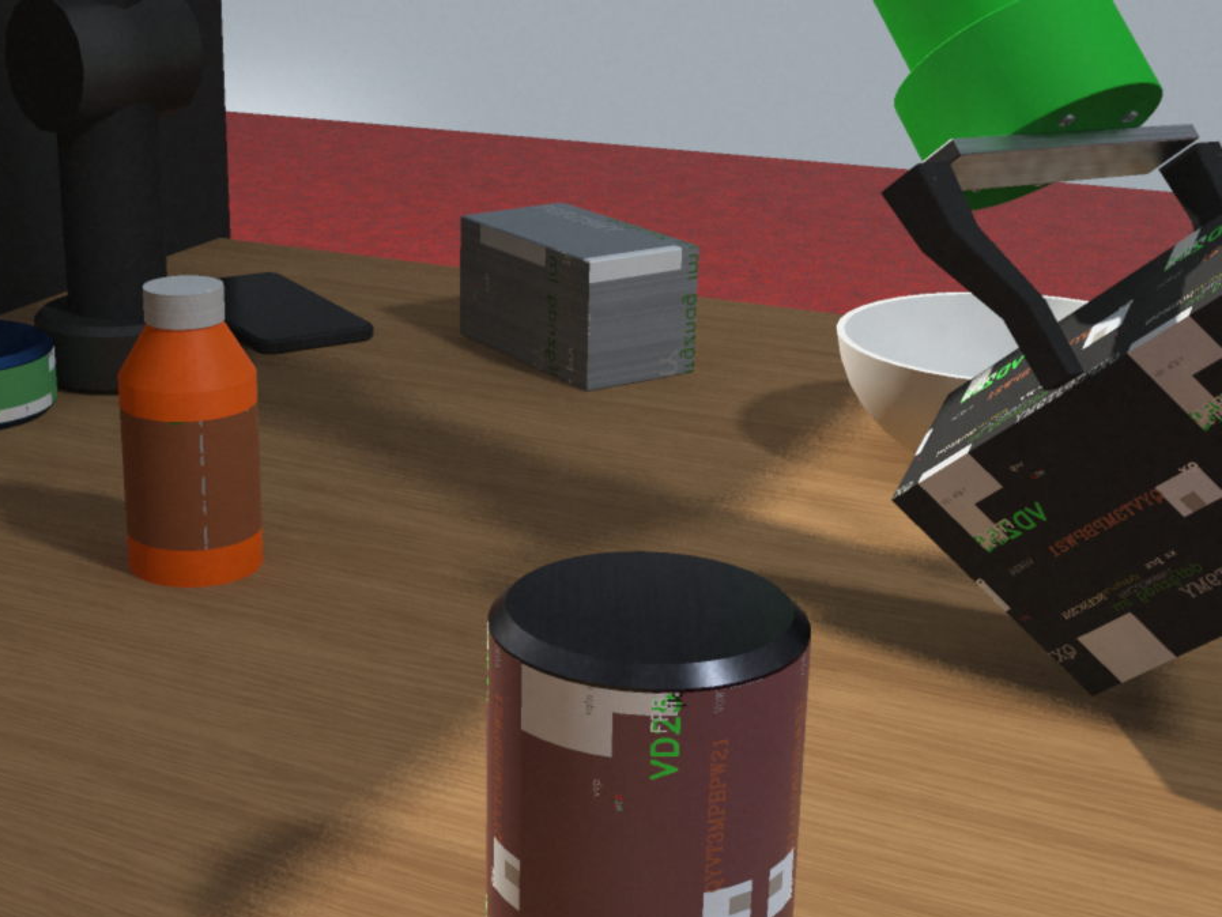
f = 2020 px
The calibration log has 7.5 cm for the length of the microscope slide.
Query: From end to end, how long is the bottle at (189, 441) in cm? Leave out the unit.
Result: 11.7
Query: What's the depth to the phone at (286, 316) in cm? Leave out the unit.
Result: 110.5
